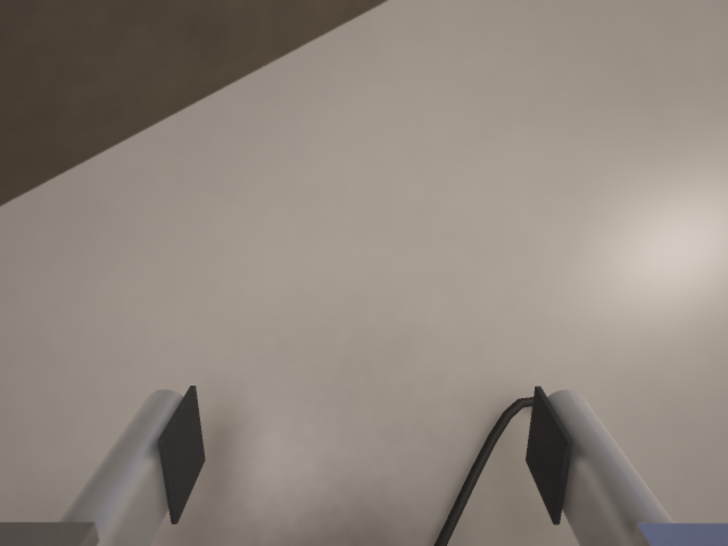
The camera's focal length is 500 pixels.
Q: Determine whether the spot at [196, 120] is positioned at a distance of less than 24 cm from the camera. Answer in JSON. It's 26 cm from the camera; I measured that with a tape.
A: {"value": false}
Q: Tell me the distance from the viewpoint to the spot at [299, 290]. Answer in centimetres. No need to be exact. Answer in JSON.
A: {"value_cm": 23}
